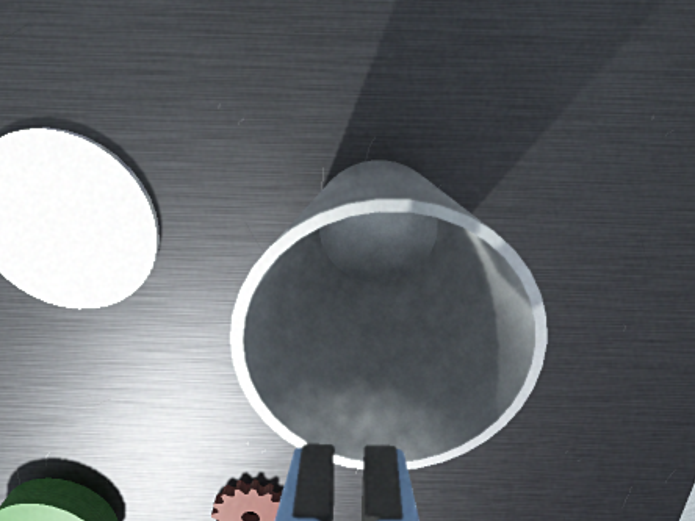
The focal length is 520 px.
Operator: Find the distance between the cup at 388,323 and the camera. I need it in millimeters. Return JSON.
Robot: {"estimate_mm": 219}
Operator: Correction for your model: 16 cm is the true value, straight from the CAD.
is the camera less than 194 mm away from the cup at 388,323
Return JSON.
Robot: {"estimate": true}
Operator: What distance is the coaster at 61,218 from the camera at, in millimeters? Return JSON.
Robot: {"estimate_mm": 176}
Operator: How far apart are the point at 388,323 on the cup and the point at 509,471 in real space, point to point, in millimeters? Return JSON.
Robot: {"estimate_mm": 106}
